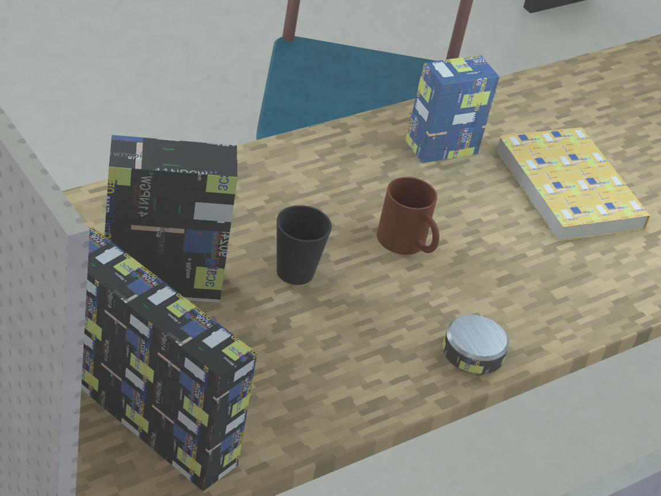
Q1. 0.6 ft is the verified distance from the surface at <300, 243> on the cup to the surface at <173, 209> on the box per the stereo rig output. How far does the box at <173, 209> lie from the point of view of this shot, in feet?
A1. about 5.5 ft

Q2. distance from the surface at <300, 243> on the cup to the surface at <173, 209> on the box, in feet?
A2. 0.6 ft

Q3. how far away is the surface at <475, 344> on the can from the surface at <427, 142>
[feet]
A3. about 1.3 ft

